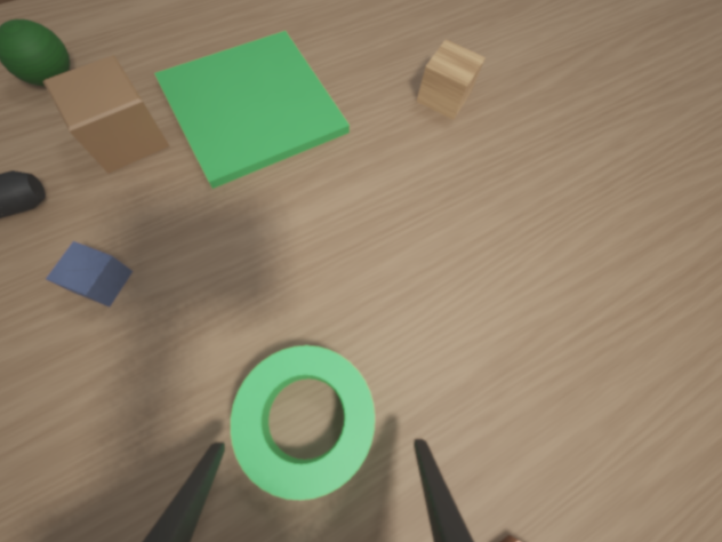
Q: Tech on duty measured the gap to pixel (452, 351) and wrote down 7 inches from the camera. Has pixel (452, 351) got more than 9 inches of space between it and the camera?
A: Nope.
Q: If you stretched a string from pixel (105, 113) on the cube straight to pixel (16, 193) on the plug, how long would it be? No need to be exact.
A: It comes to 2 inches.
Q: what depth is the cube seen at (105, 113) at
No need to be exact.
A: 7 inches from the camera.
